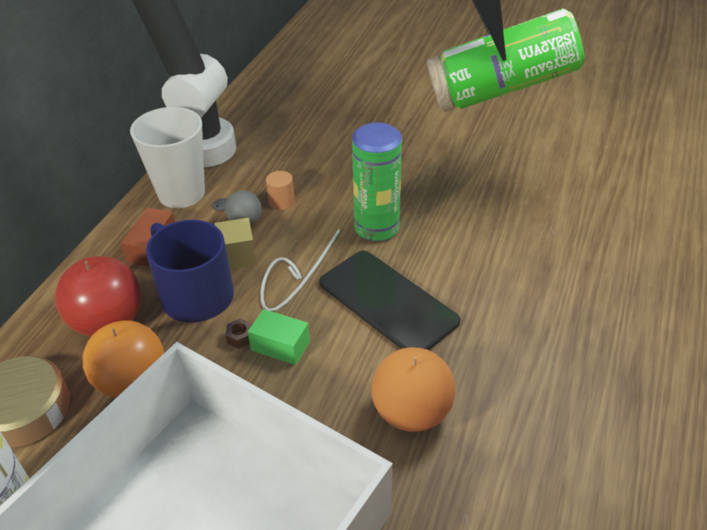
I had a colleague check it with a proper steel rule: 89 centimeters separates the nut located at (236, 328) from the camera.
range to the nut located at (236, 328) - 89 centimeters
